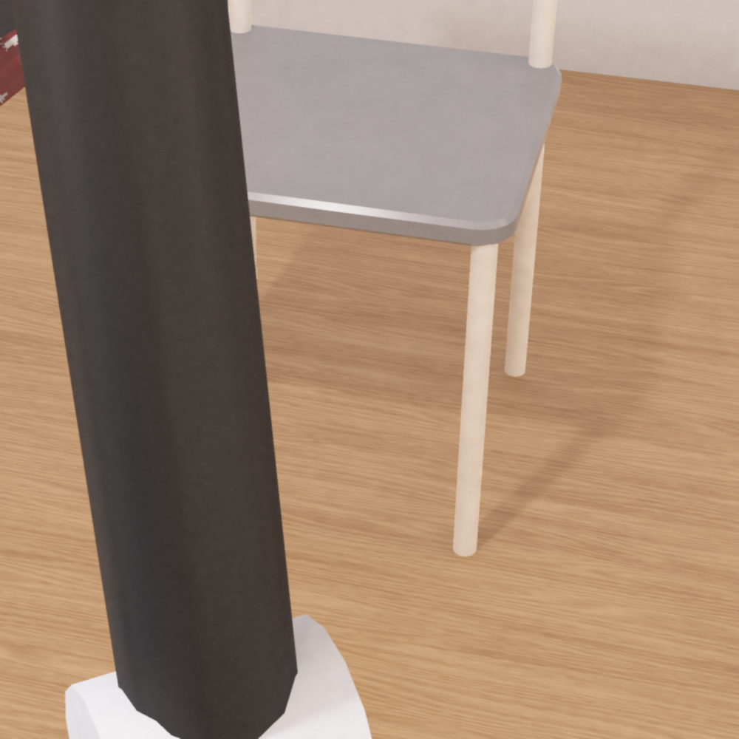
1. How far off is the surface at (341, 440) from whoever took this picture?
about 227.3 cm
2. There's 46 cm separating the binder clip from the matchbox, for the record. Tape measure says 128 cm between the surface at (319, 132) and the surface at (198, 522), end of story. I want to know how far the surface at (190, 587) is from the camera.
about 63.4 cm
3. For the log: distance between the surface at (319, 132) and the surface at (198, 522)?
128 cm
